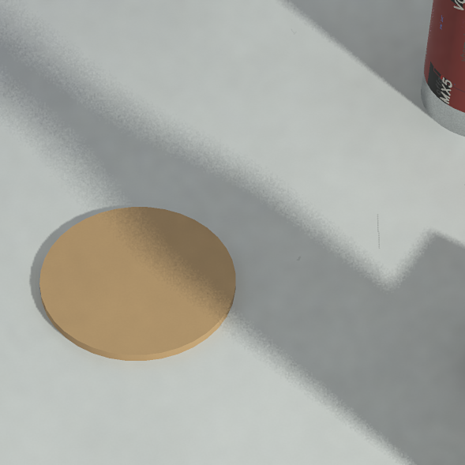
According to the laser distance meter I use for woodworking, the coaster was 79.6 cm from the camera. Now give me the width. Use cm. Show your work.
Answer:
Depth = 79.6 cm (your figure)
Endpoints: (39, 283), (234, 283)
Span in pixels = 234 - 39 = 195 px
Focal length ≈ 1740 px
Real span = depth · span in pixels / focal length = 79.6 · 195 / 1740 = 8.9 cm
